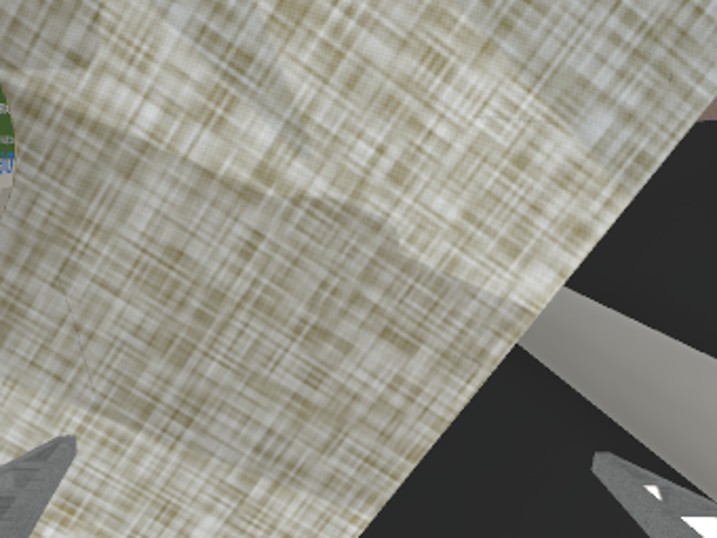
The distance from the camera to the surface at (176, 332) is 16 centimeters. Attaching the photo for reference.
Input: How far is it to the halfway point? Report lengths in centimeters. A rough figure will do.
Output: 8 centimeters
